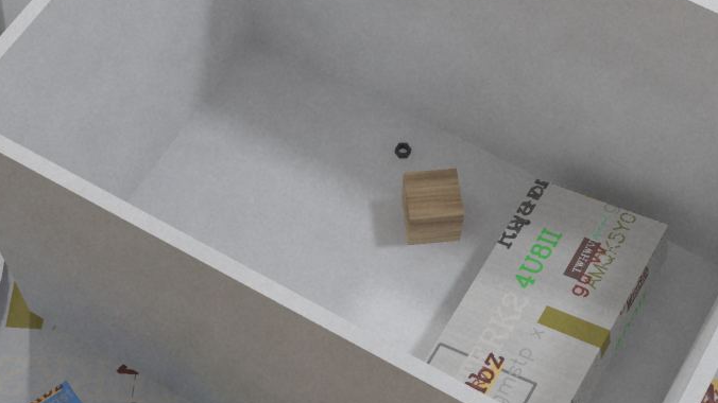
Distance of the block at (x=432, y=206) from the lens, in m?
Estimated at 0.817 meters.
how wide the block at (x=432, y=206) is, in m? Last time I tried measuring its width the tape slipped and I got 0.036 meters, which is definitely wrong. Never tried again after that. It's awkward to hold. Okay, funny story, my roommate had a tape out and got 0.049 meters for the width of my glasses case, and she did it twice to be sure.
0.037 meters, roughly.
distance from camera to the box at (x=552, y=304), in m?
Somewhere near 0.775 meters.
